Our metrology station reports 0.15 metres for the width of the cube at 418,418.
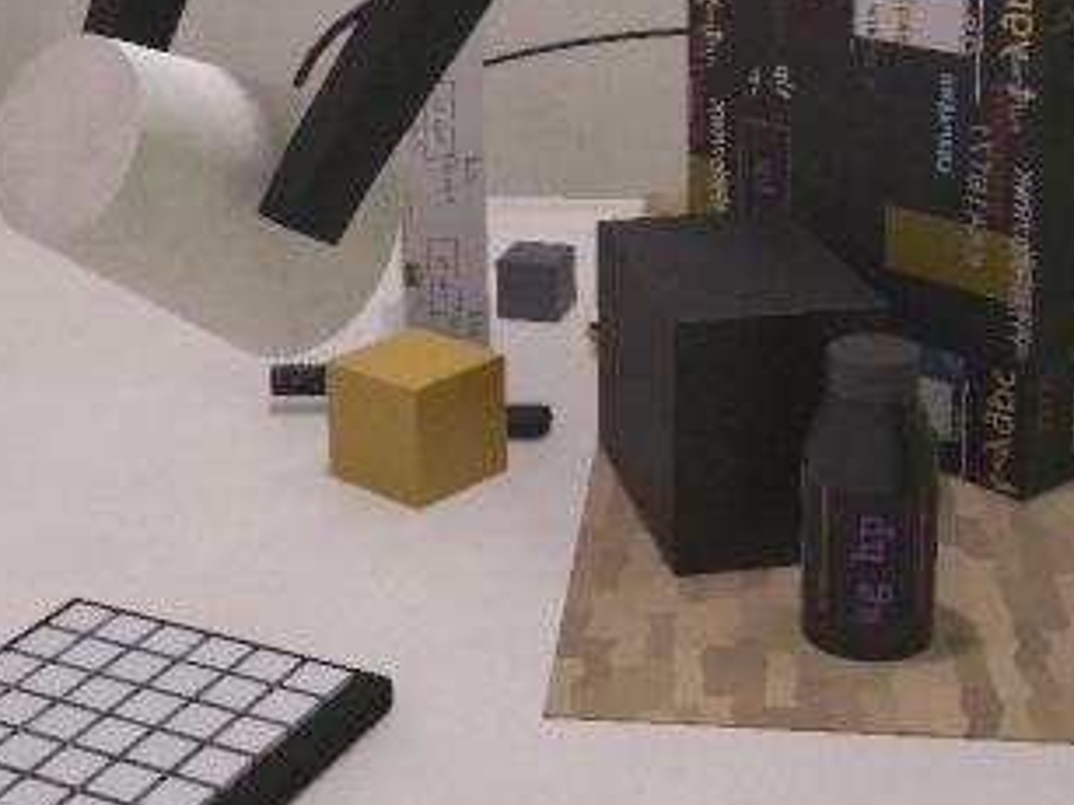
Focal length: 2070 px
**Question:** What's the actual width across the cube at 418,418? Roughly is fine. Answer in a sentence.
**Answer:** Edge to edge, the cube at 418,418 spans 0.15 metres.

